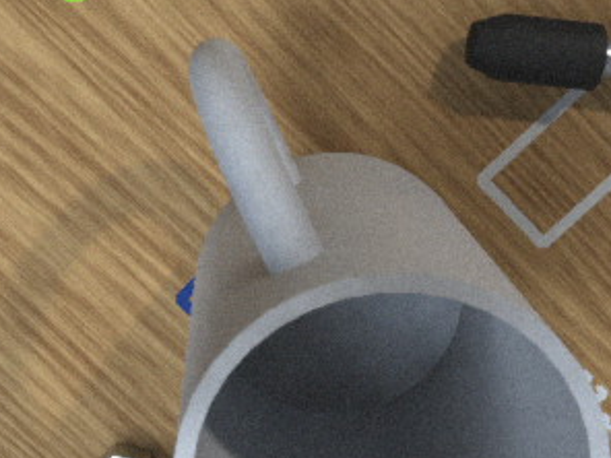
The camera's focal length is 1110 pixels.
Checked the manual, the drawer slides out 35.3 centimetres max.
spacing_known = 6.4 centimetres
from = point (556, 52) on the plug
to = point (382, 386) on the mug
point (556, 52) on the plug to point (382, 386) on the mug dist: 6.4 centimetres
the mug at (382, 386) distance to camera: 19.6 centimetres
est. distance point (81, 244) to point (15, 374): 2.7 centimetres
